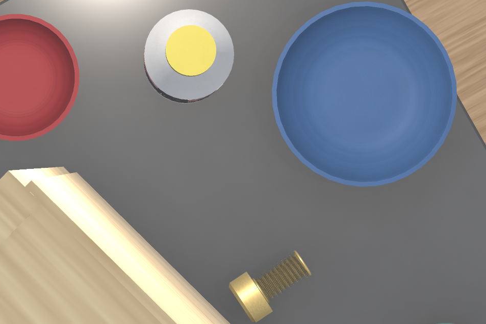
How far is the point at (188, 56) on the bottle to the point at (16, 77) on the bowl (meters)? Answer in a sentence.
Going straight from the point at (188, 56) on the bottle to the point at (16, 77) on the bowl covers 0.19 m.
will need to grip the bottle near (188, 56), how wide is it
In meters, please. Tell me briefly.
The bottle near (188, 56) measures 0.06 m across.
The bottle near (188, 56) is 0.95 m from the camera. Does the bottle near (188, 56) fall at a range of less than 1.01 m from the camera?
yes
